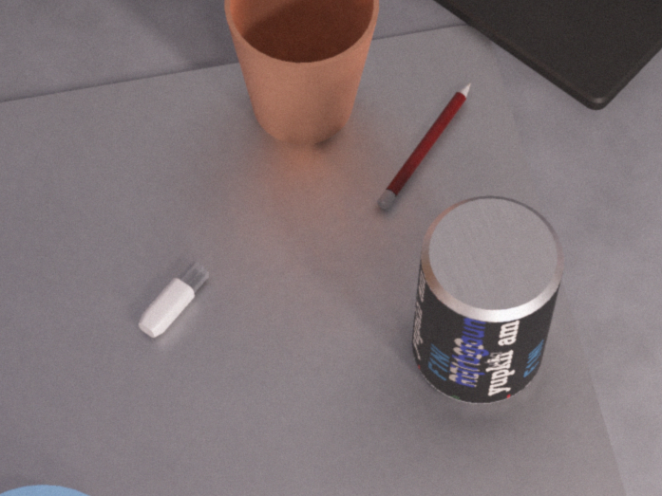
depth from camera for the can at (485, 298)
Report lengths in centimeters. ~99.8 cm.
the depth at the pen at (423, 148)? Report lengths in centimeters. ~116.1 cm.
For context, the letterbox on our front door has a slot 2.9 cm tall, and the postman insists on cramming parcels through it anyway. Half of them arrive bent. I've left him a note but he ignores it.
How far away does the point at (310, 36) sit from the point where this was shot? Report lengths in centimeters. ~117.7 cm.
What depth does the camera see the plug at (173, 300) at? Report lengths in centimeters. ~110.6 cm.
